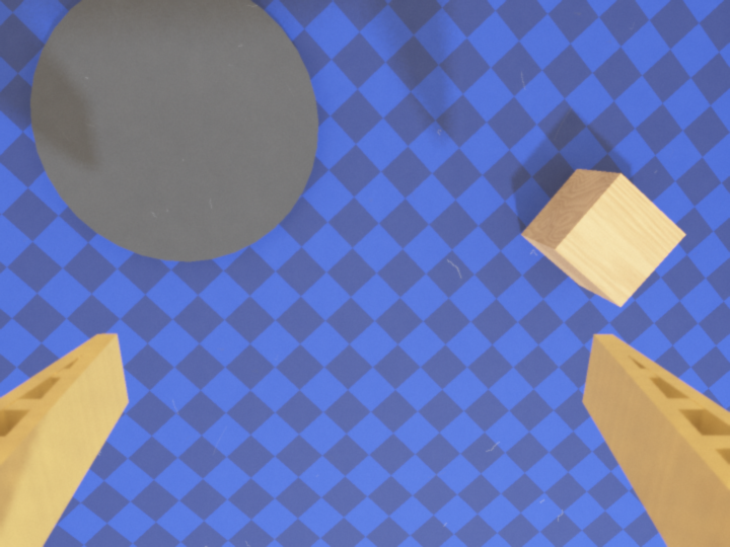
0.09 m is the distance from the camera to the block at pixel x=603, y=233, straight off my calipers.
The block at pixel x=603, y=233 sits 0.09 m from the camera.
